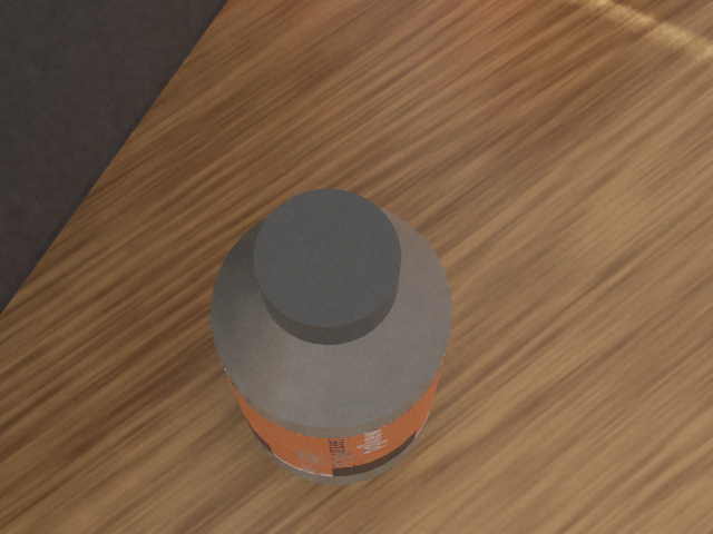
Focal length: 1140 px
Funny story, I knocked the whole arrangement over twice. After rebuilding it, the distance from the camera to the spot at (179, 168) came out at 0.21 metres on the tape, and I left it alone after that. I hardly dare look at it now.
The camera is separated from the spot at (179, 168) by 0.21 metres.
